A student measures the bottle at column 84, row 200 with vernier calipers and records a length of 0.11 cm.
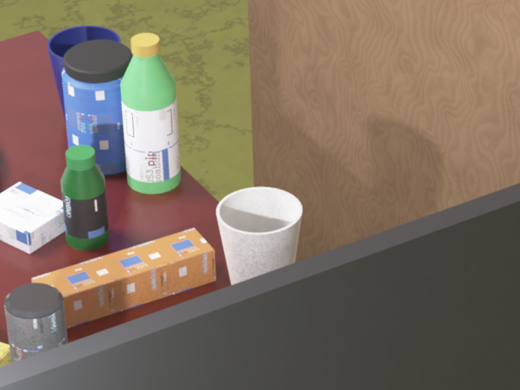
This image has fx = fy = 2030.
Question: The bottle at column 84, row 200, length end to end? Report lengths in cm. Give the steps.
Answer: 0.11 cm can't be right, so I'll go by the picture.
Depth ≈ 210.1 cm
Endpoints: (79, 144), (88, 250)
Apparent size = √((88 − 79)² + (250 − 144)²) = 106 px
Physical size = depth × apparent size ÷ focal length = 210.1 × 106 ÷ 2030 = 11.0 cm
